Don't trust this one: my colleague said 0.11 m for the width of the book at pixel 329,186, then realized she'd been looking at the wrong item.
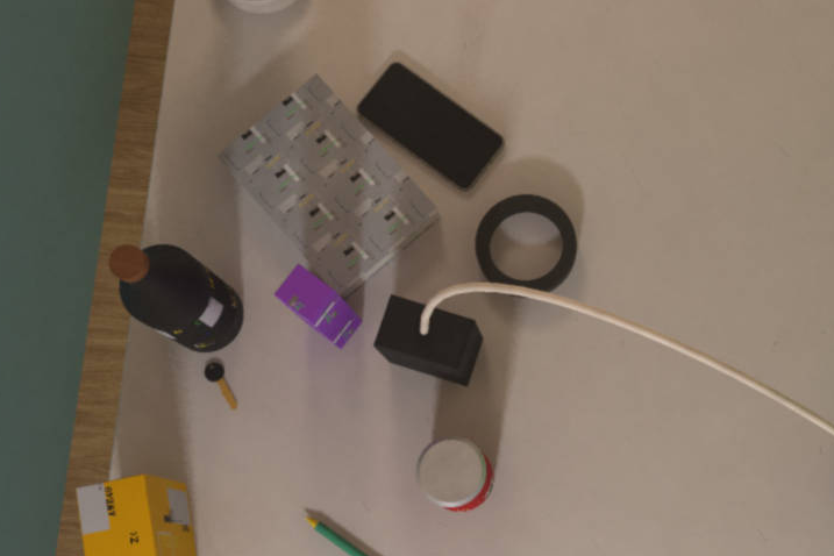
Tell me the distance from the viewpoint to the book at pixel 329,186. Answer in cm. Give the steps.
Actual size ≈ 13.2 cm
Edge pixels: (281, 228), (379, 143)
Apparent size = √((379 - 281)² + (228 - 143)²) = 130 px
Focal length ≈ 1680 px
Distance = focal length · actual size / apparent size = 1680 · 13.2 / 130 = 170.6 cm
